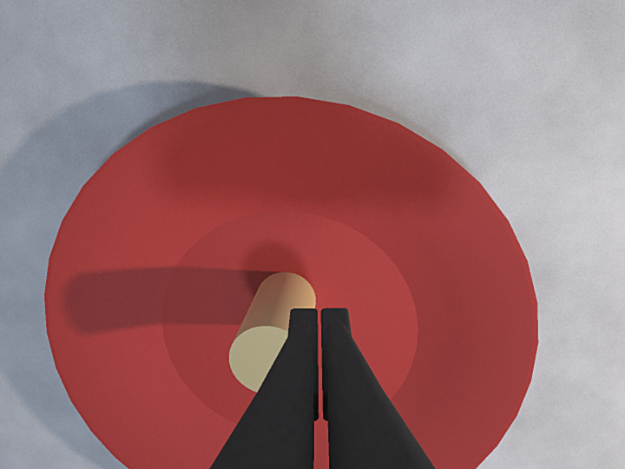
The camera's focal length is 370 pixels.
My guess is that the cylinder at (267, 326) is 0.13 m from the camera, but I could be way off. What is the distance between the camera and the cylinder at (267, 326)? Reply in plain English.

The depth at the cylinder at (267, 326) is 0.148 m.

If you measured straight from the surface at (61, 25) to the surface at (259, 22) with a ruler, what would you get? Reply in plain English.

Straight-line distance, the surface at (61, 25) to the surface at (259, 22): 0.097 m.

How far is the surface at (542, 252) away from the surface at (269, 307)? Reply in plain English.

Going straight from the surface at (542, 252) to the surface at (269, 307) covers 0.146 m.

